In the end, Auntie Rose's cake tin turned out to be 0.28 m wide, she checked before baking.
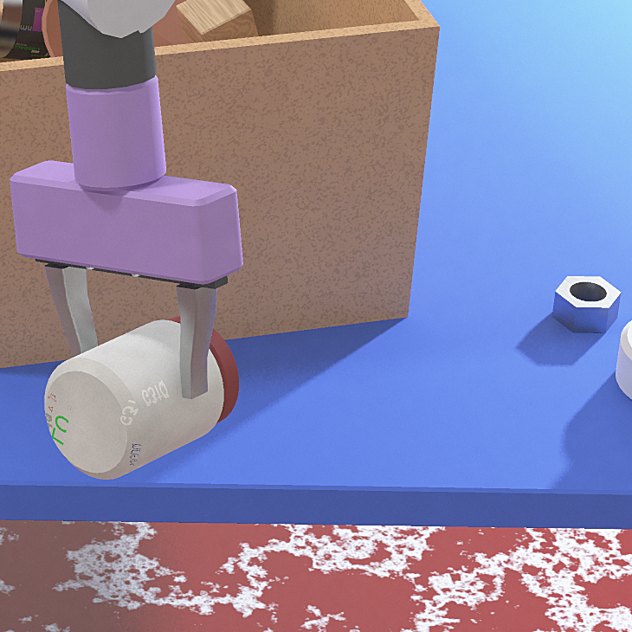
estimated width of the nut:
0.04 m
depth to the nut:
2.72 m
